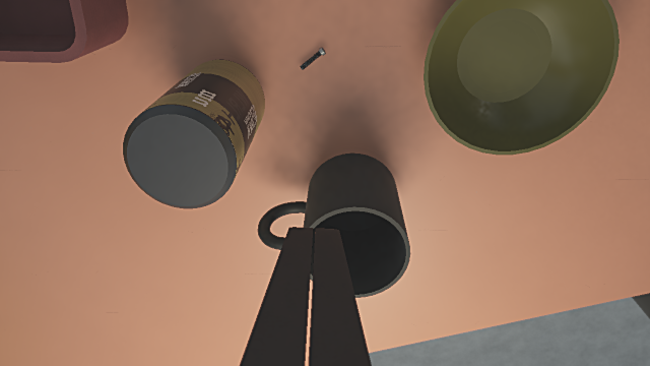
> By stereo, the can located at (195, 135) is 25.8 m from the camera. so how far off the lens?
It looks closer to 25.8 cm, so I'd double-check that 25.8 m.
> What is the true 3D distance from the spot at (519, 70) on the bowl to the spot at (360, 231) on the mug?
approx 18.6 cm
